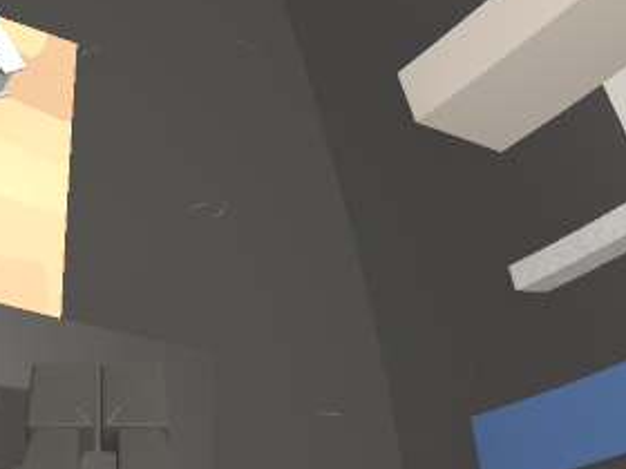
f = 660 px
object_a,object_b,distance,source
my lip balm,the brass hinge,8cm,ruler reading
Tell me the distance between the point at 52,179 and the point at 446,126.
199.7cm
